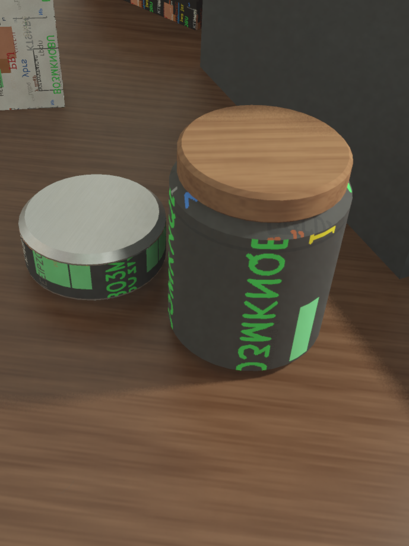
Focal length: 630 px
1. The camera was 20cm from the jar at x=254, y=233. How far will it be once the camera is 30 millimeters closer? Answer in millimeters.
170 millimeters
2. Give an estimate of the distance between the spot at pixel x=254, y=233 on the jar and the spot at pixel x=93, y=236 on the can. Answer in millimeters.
approximately 90 millimeters
